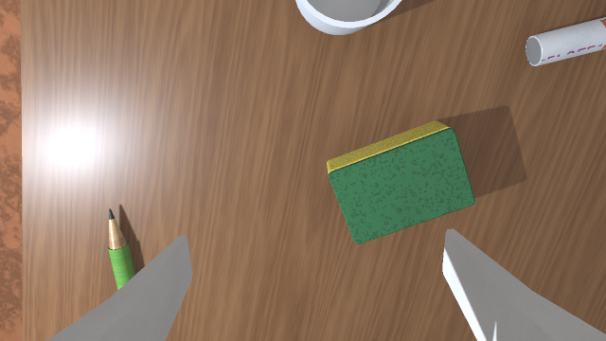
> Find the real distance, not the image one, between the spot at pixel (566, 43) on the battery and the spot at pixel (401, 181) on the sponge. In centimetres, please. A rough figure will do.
14 centimeters
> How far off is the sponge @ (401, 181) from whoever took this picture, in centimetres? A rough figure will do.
27 centimeters
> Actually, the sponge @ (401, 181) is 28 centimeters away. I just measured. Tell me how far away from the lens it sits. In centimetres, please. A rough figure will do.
28 centimeters
